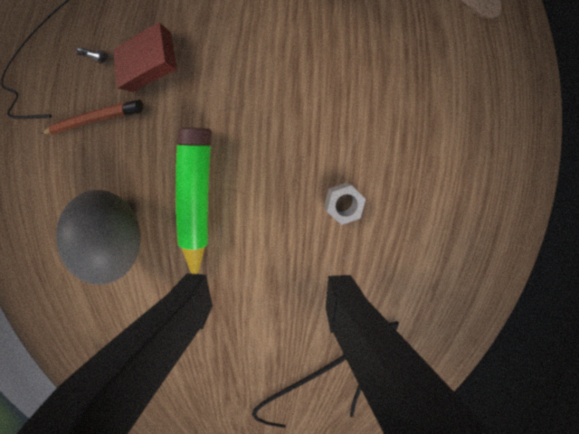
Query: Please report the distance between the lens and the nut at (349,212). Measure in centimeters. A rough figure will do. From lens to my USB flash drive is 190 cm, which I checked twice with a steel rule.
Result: About 13 cm
